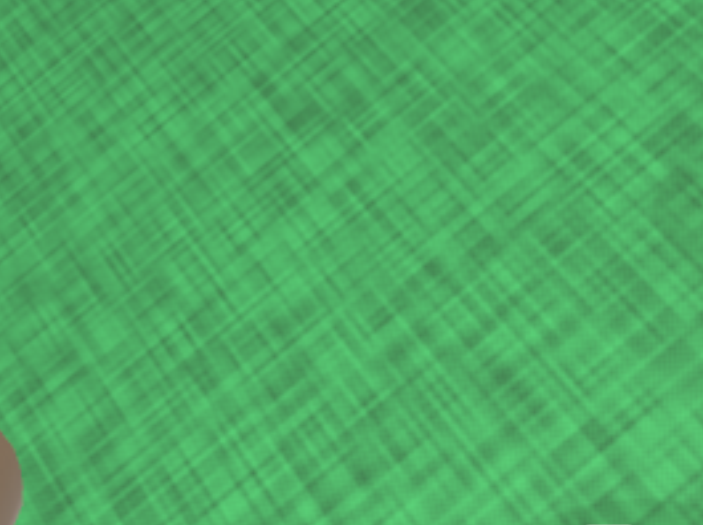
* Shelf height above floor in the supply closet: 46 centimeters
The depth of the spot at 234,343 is 51 centimeters.
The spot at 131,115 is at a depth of 57 centimeters.
